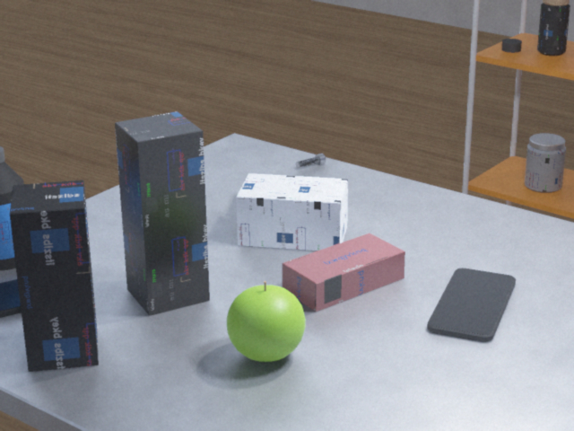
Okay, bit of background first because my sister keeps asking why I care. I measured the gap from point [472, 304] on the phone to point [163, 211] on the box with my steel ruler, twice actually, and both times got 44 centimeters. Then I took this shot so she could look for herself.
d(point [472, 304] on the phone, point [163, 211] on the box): 44 centimeters
